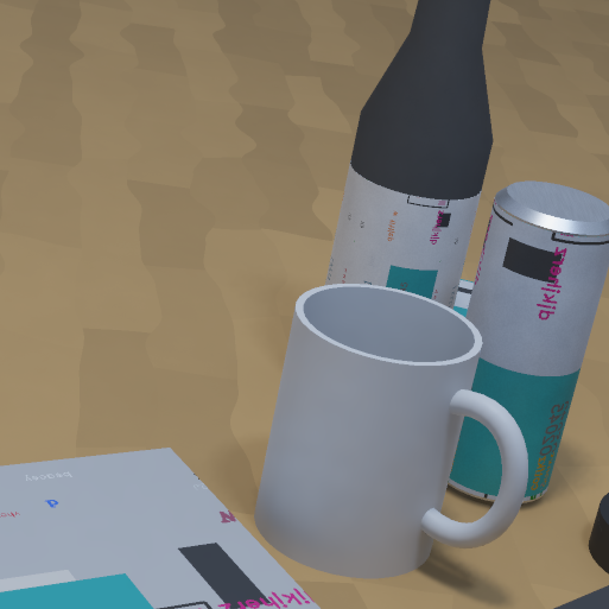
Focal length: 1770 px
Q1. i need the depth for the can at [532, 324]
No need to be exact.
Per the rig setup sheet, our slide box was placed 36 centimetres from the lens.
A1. approx. 73 centimetres

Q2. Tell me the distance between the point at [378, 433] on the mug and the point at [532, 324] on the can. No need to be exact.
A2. approx. 10 centimetres

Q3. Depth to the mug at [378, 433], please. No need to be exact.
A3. approx. 67 centimetres

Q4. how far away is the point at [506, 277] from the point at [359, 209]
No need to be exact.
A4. approx. 9 centimetres

